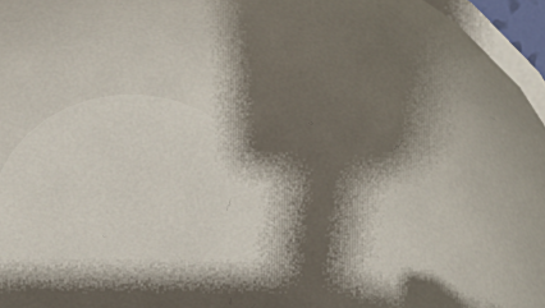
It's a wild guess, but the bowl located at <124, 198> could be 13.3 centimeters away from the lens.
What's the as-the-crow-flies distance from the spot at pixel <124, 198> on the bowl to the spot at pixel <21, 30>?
4.4 centimeters.
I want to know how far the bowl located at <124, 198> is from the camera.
17.6 centimeters.
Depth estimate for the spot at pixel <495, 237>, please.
15.2 centimeters.
